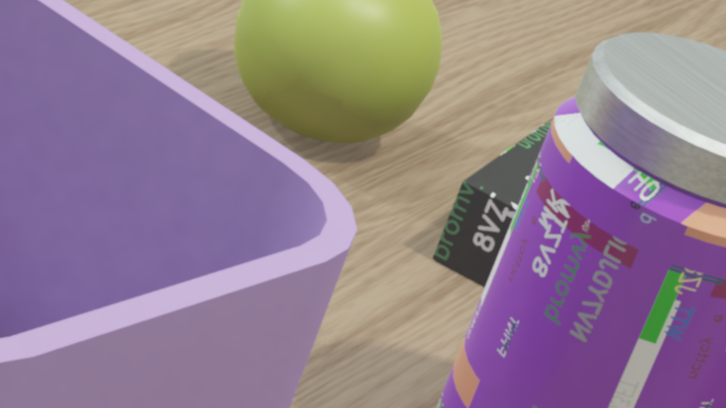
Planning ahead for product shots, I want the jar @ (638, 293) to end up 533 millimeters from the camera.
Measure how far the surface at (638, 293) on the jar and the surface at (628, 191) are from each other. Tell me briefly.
Close to 24 millimeters.

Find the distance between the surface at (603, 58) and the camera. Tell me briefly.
Somewhere near 625 millimeters.

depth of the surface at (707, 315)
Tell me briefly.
617 millimeters.

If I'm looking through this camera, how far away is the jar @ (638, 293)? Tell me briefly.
About 615 millimeters from the camera.

